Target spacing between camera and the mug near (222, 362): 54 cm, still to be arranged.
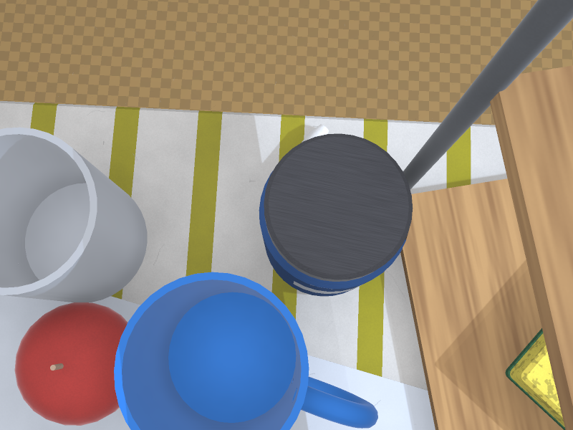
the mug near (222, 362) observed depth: 34 cm
